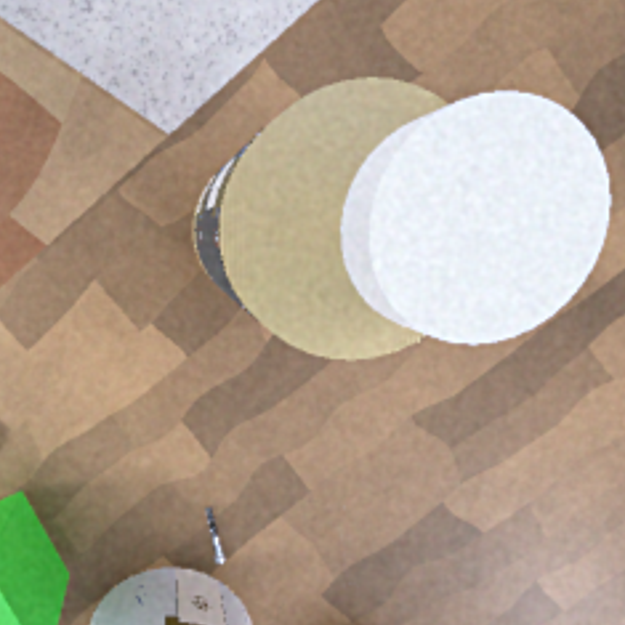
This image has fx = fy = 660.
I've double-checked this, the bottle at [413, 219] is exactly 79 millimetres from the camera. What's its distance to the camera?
79 millimetres.

